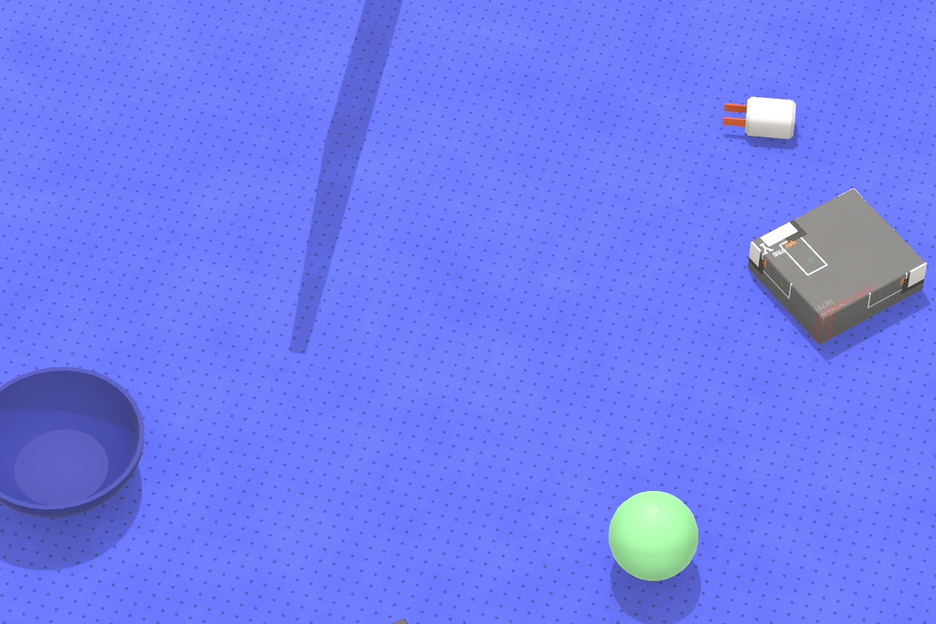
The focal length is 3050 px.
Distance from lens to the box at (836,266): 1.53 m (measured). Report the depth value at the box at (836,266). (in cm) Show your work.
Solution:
Distance from the camera ≈ 153.0 cm (your figure)
There's nothing to calculate: the depth is 153.0 cm.
